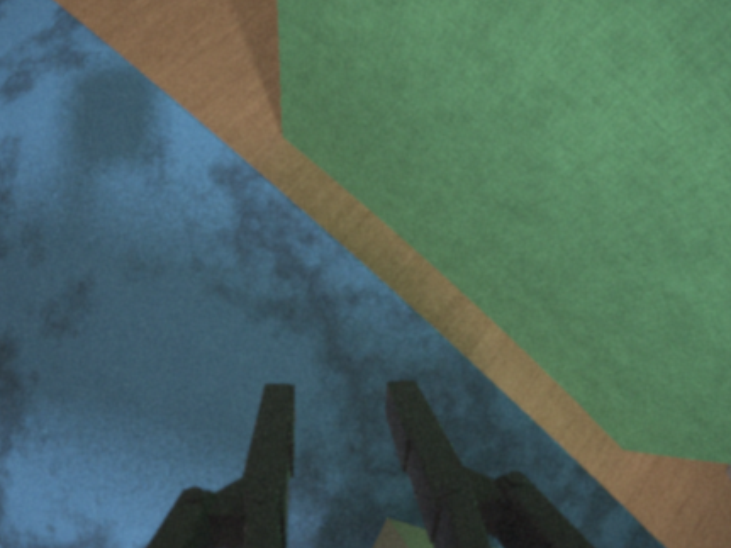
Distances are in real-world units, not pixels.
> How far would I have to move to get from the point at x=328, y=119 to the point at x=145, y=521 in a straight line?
78.4cm
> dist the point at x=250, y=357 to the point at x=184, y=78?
110.4cm
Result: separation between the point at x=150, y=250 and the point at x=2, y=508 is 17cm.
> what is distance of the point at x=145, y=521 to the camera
17.9cm
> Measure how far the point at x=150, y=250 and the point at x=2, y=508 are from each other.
17cm
